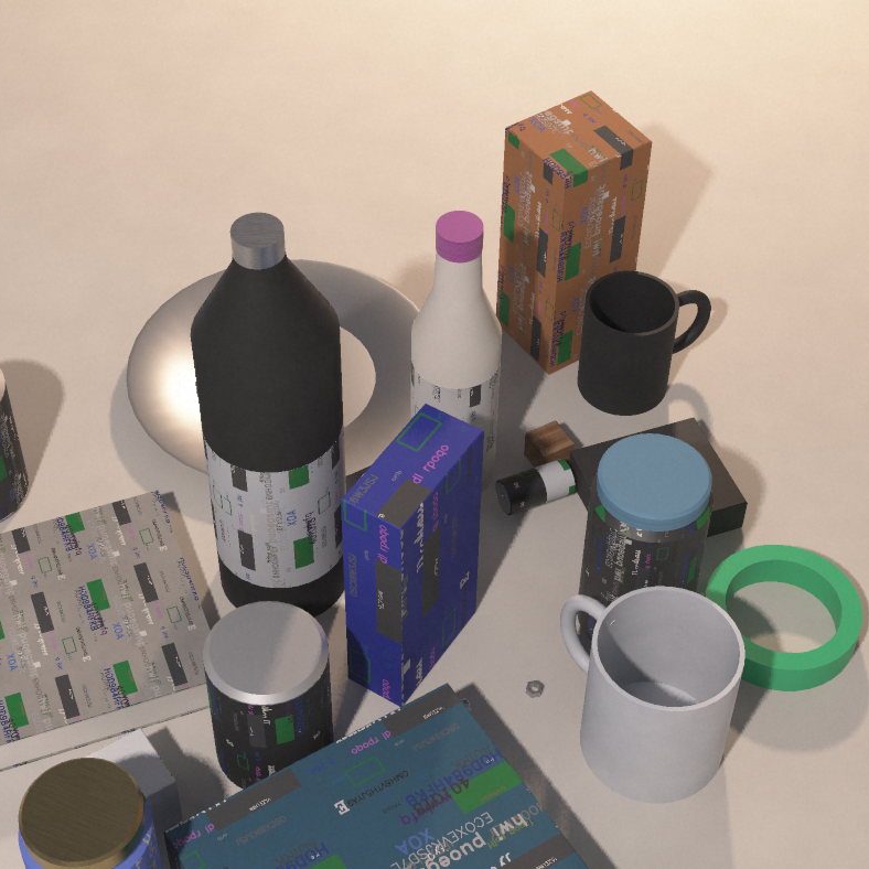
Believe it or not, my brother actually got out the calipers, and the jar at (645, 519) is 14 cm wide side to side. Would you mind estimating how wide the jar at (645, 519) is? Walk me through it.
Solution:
Actual span = 14.0 cm, as given
There's nothing to calculate: the width is 14.0 cm.
